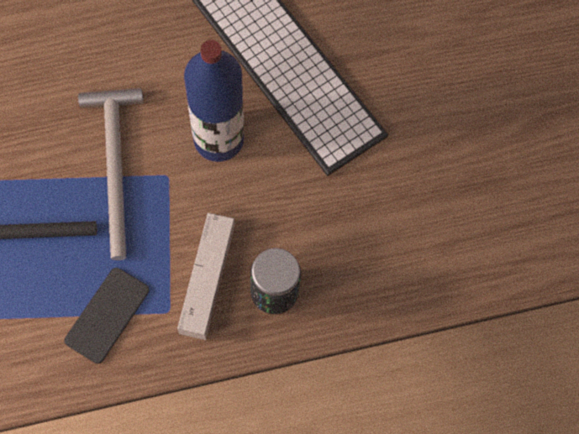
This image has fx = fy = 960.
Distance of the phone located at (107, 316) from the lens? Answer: Approx. 1.56 m
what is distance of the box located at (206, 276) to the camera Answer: Approx. 1.55 m
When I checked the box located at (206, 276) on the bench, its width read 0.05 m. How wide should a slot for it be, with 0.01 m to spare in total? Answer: 0.06 m
